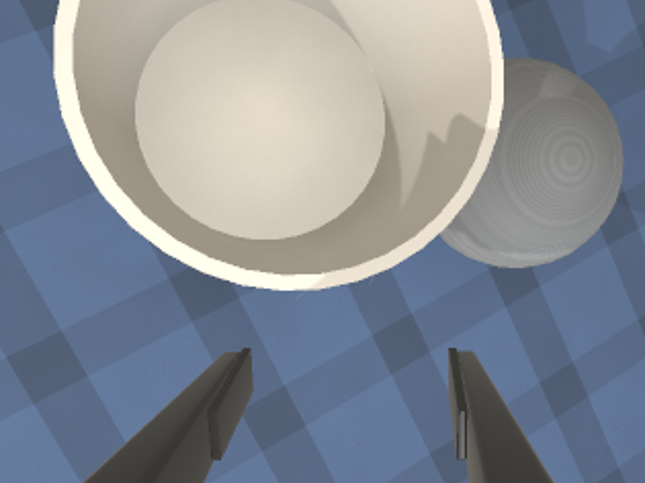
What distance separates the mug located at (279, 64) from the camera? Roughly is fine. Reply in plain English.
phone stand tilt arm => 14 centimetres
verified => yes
Somewhere near 20 centimetres.
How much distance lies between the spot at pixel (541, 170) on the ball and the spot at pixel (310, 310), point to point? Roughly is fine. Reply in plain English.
Close to 10 centimetres.
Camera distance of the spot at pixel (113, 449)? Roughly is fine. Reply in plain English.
Somewhere near 21 centimetres.
